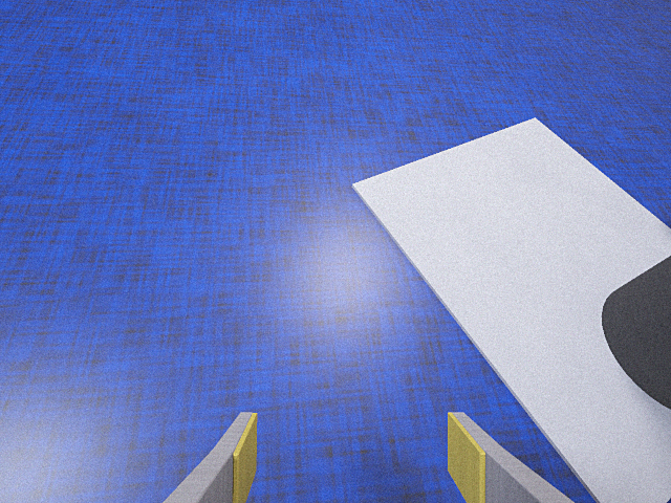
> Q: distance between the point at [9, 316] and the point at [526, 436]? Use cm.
About 29 cm
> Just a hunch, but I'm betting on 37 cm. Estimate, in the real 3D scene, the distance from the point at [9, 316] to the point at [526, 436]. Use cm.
About 29 cm
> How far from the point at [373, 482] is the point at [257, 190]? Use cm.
About 20 cm
